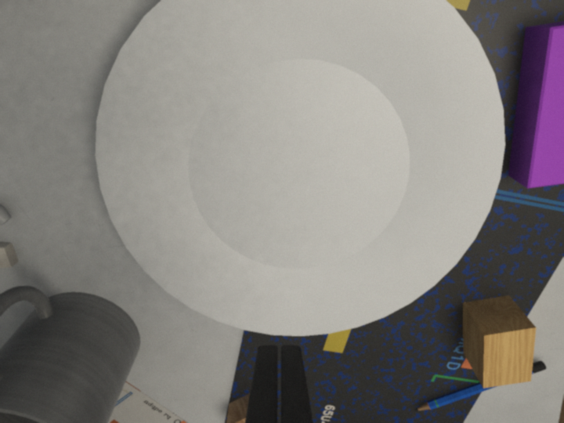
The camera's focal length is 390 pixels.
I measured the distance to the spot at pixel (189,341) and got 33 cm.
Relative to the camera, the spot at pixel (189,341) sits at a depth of 33 cm.
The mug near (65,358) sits 25 cm from the camera.
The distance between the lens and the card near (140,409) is 36 cm.
